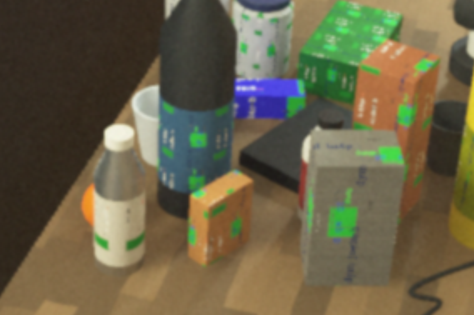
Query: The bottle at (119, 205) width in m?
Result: 0.05 meters
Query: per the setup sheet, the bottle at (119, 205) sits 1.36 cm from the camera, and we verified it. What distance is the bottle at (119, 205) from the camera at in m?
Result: Roughly 1.36 meters. The 1.36 cm figure must have the wrong number or unit.
